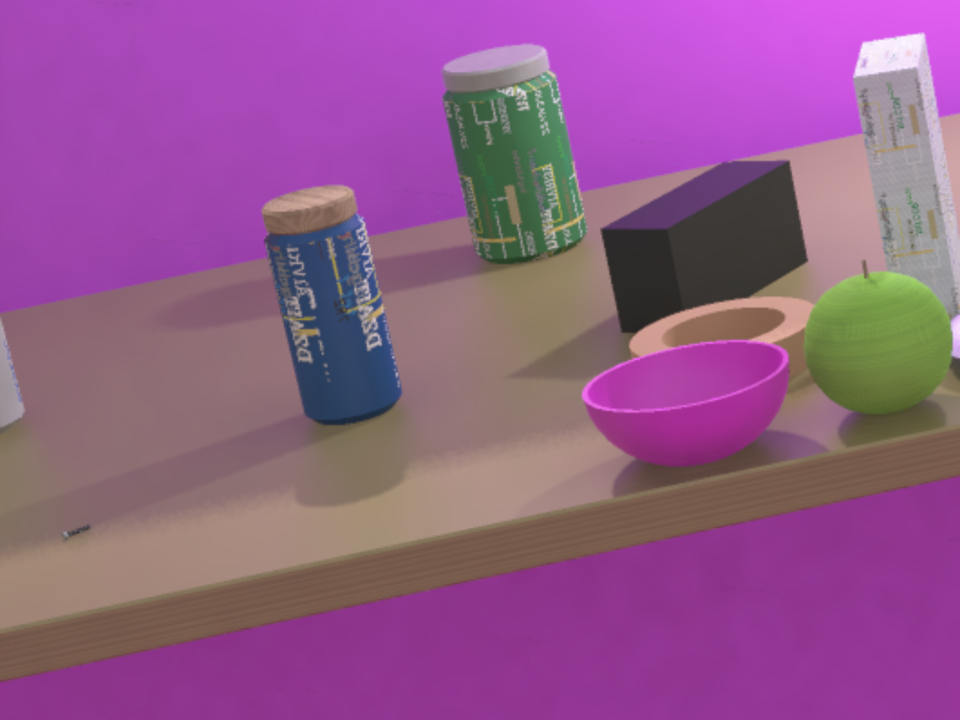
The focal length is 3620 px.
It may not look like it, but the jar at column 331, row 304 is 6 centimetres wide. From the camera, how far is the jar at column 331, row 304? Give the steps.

Actual size = 6.0 cm (from the question)
Edge pixels: (283, 316), (380, 294)
Size in pixels = sqrt((380 - 283)**2 + (316 - 294)**2) = 99 px
Distance from the camera = focal length * actual size / size in pixels = 3620 * 6.0 / 99 = 219.4 cm
